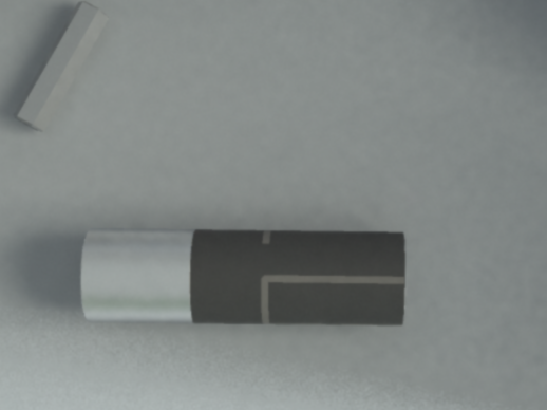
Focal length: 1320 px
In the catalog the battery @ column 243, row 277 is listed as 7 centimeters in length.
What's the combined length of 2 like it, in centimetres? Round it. 14
